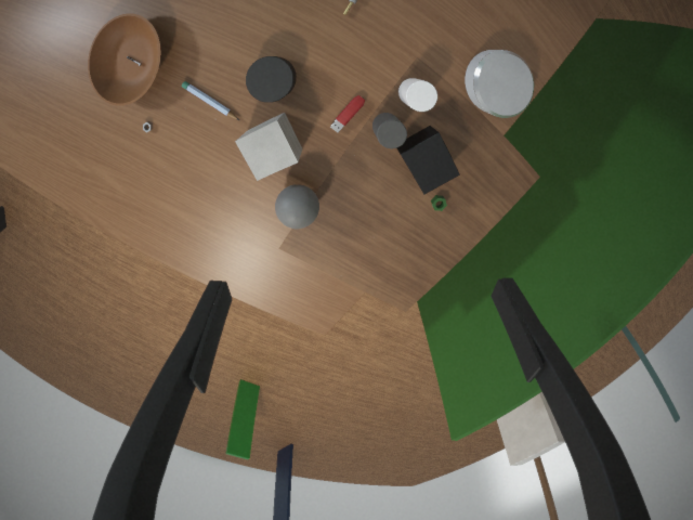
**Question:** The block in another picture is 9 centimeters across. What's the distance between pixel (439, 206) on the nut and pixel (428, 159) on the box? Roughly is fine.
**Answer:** 9 centimeters.

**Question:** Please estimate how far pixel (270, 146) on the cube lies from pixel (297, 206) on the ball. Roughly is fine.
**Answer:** 8 centimeters.

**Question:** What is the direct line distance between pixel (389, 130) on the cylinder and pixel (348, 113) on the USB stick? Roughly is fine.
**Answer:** 6 centimeters.

